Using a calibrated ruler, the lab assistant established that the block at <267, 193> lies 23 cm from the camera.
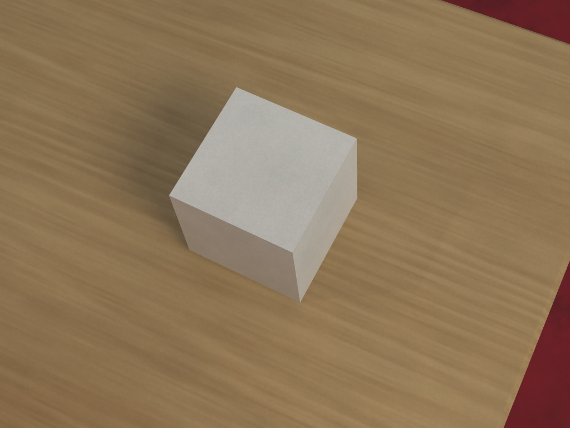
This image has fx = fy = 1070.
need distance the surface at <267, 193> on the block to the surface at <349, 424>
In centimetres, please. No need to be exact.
6

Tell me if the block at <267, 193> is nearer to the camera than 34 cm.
Yes.

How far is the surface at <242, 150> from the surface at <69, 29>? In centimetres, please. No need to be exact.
8

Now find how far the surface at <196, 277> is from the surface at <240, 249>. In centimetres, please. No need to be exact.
2

